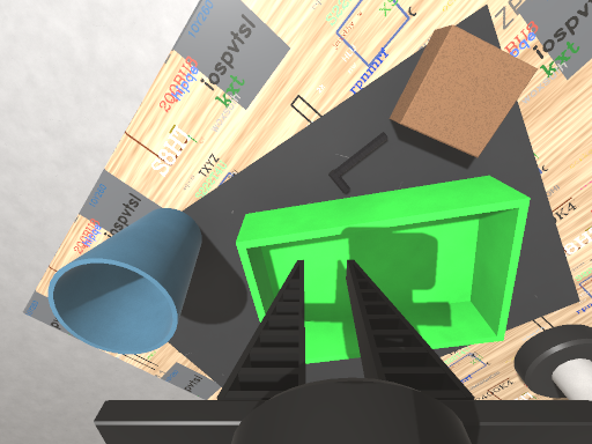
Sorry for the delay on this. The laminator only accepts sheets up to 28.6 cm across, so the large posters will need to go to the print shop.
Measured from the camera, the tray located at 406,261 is 27 cm away.
